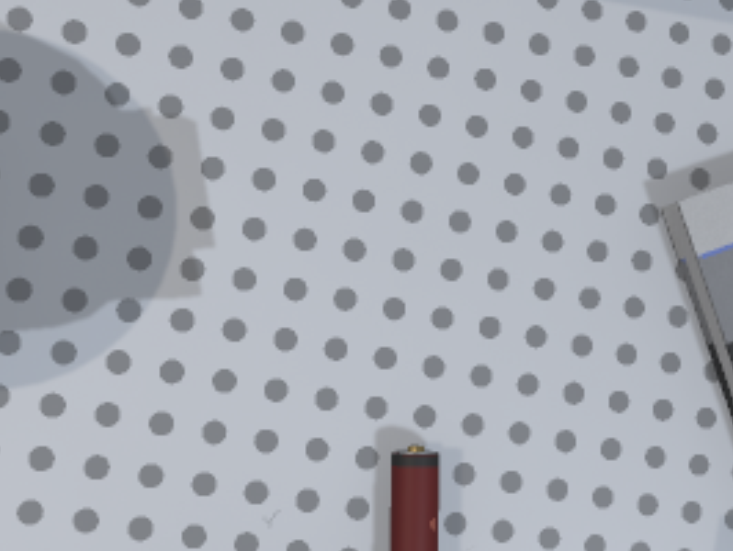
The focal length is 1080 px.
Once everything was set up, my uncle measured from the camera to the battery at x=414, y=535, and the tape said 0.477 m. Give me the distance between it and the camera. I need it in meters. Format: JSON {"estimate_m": 0.477}
